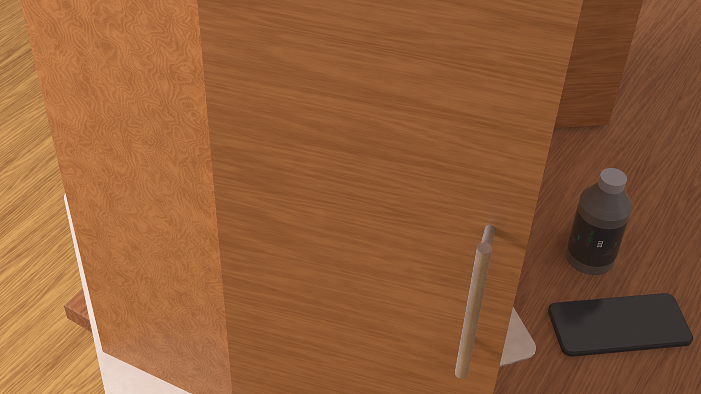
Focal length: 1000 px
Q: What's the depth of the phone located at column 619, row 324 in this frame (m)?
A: The camera is 1.145 m from the phone located at column 619, row 324.
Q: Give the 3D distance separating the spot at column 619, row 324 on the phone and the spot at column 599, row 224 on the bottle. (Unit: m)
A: Approximately 0.117 m.
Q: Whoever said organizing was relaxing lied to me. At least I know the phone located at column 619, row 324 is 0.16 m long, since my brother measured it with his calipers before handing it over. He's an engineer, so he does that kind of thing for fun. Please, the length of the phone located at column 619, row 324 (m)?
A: You said it's 0.16 m.
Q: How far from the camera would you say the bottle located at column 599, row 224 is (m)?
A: The depth is 1.186 m.
